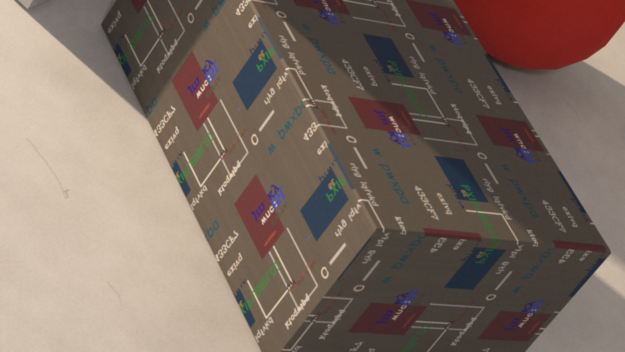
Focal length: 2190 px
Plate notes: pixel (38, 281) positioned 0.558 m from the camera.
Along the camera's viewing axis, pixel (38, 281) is 0.558 m out.
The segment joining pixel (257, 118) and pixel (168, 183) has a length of 0.039 m.
